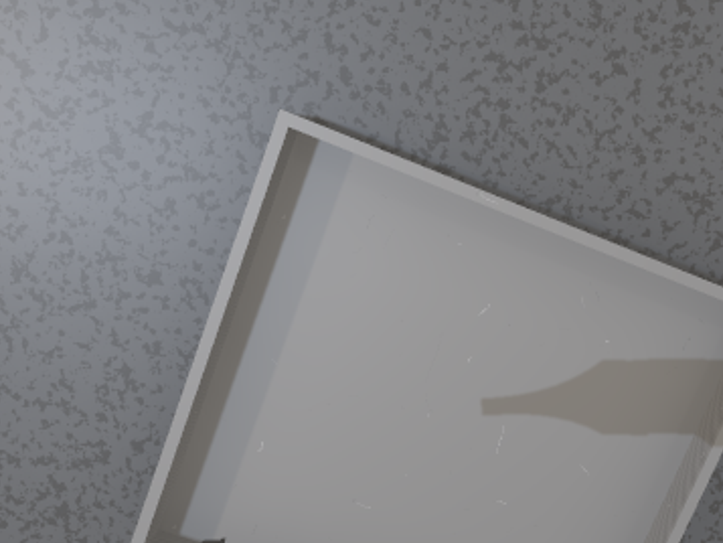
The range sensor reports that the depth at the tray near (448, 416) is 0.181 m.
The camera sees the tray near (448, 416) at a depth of 0.181 m.
